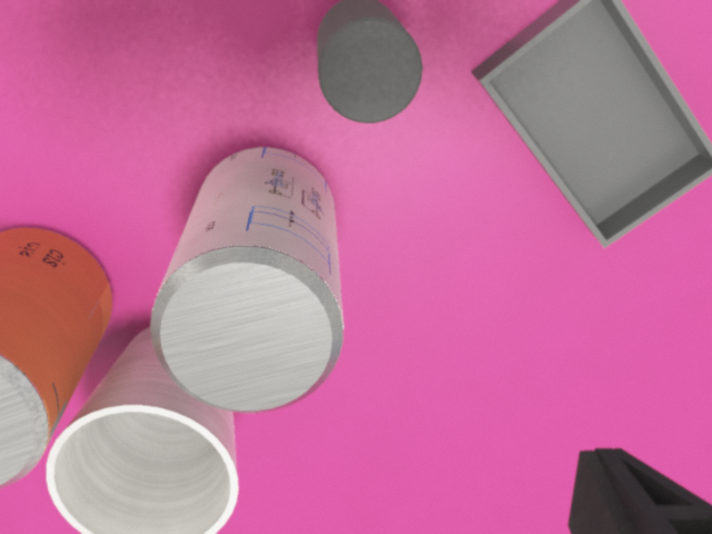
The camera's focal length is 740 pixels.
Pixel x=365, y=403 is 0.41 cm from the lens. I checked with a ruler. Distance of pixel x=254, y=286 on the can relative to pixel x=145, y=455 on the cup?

~0.175 m

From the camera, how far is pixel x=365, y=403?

I think there's been a mix-up: it looks like 0.411 m, not 0.41 cm.

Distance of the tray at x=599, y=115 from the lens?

~0.345 m

